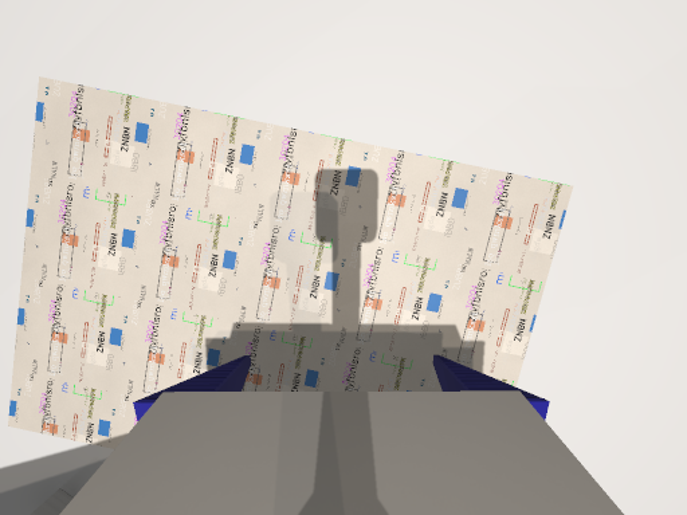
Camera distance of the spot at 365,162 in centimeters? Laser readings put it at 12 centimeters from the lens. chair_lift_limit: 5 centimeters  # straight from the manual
12
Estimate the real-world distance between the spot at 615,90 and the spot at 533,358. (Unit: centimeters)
12
